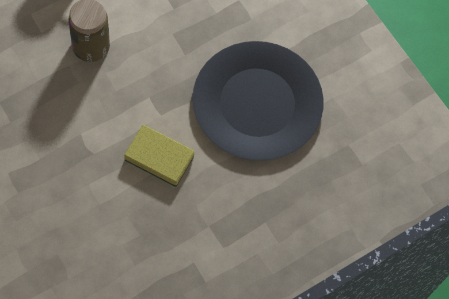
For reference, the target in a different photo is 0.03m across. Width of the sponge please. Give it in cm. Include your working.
Depth ≈ 191.0 cm
Edge pixels: (149, 173), (168, 137)
Apparent span = sqrt((168 - 149)^2 + (173 - 137)^2) = 41 px
Focal length ≈ 1110 px
Physical span = depth * apparent span / focal length = 191.0 * 41 / 1110 = 7.1 cm
